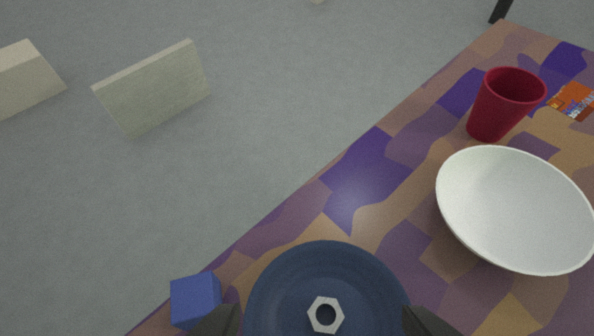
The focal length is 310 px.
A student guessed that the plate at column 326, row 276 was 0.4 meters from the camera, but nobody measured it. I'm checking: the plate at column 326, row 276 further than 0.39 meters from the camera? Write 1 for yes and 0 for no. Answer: 0
